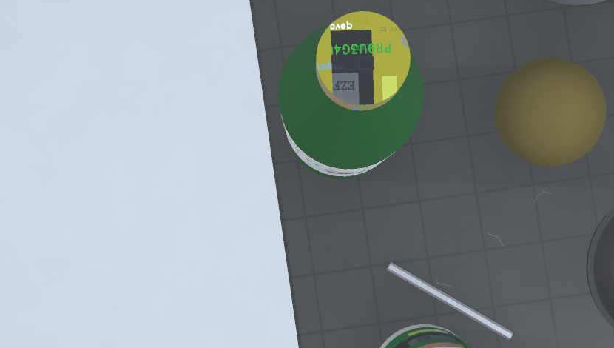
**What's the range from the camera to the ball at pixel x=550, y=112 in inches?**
19.3 inches

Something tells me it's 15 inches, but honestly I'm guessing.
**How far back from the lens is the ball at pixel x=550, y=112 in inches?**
19.3 inches

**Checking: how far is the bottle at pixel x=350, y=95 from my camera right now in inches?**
12.4 inches

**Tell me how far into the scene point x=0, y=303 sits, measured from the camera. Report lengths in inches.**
55.3 inches

